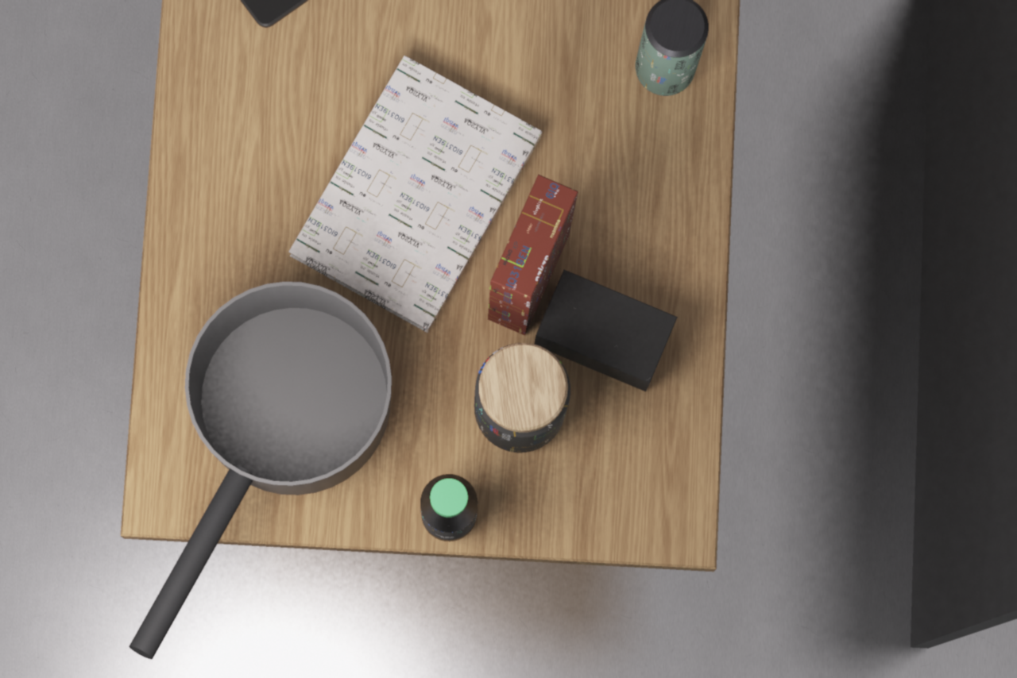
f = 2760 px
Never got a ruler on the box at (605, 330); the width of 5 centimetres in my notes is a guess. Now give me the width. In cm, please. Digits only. 7
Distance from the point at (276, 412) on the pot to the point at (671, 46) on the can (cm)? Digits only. 46
